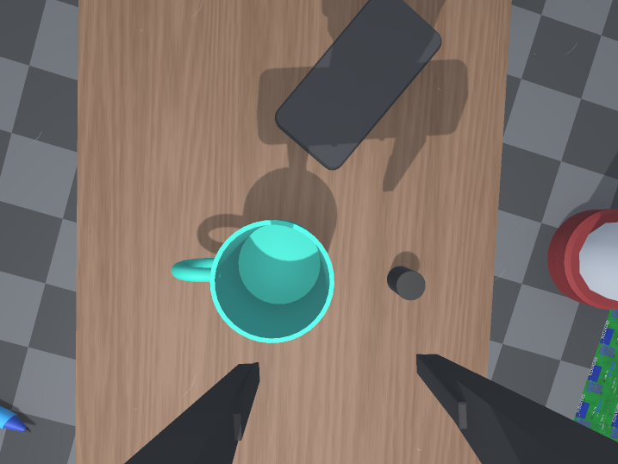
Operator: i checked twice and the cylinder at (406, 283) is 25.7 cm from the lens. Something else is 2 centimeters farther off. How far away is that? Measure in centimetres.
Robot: 27.7
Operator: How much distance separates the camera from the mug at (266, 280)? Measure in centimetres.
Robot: 27.6
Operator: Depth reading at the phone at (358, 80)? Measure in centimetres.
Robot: 26.7
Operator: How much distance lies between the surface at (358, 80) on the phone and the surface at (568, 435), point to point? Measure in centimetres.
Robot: 26.8
